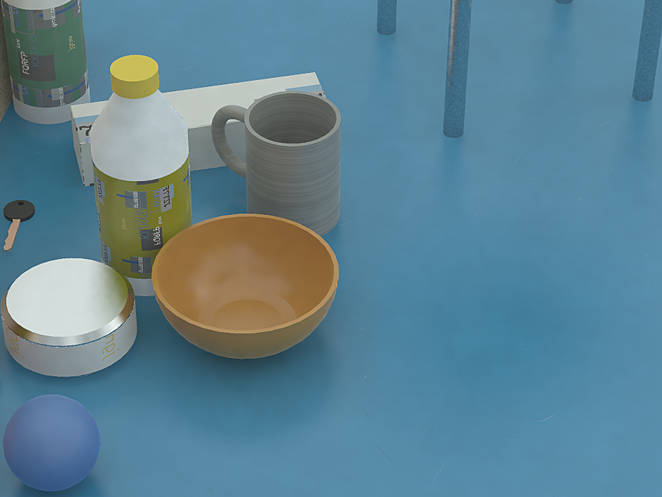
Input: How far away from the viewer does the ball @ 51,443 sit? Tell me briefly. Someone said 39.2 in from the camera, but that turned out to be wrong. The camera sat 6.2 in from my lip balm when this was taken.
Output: Seen from the camera, the ball @ 51,443 lies at a depth of 41.5 in.
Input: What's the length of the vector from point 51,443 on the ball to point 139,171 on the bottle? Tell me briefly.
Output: Straight-line distance, point 51,443 on the ball to point 139,171 on the bottle: 7.8 in.
